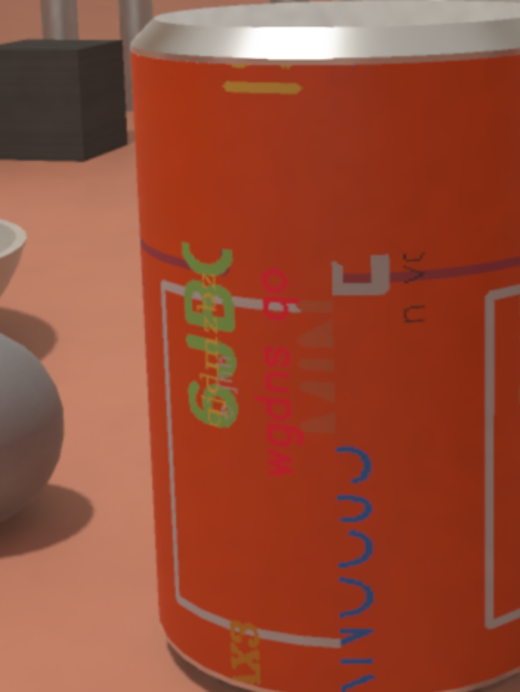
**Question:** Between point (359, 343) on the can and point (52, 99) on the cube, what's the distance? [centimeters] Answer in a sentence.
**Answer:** The distance from point (359, 343) on the can to point (52, 99) on the cube is 59.7 centimetres.

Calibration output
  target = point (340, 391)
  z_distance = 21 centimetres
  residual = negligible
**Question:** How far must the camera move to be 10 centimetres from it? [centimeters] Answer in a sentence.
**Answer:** That comes to 11 centimetres.

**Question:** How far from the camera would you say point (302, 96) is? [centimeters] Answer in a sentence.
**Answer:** The range from the camera to point (302, 96) is 20 centimetres.

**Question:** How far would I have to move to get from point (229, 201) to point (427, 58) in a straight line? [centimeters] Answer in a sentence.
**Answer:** The straight-line distance between point (229, 201) and point (427, 58) is 3.3 centimetres.

